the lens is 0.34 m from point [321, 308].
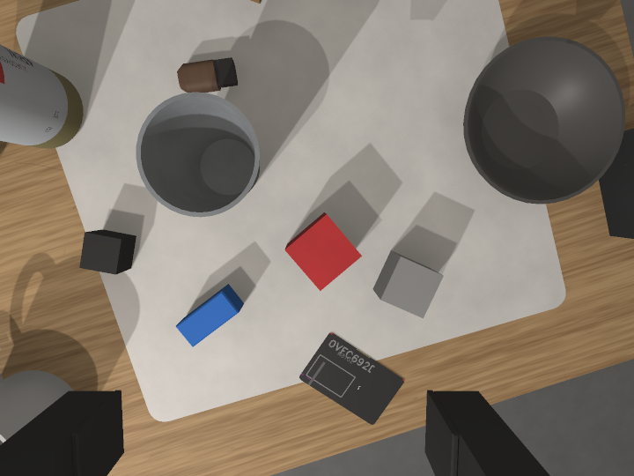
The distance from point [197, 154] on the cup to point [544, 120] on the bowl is 0.274 m.
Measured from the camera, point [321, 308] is 0.34 m away.
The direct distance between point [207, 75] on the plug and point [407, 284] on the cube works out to 0.214 m.
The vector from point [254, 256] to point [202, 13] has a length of 0.192 m.
